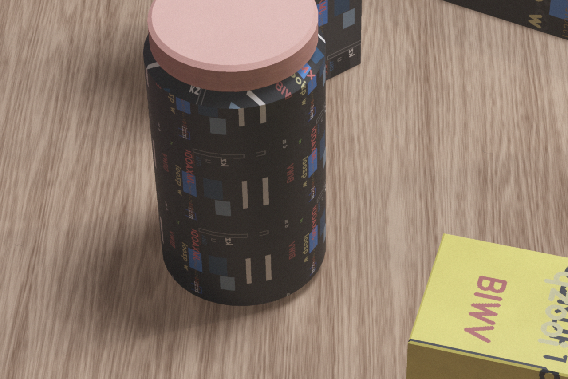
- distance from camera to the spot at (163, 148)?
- 780 millimetres
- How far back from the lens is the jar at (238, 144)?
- 756 millimetres
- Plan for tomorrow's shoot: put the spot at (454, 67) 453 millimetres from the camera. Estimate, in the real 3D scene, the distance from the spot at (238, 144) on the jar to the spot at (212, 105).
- 24 millimetres
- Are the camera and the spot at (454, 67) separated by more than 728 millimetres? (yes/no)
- yes
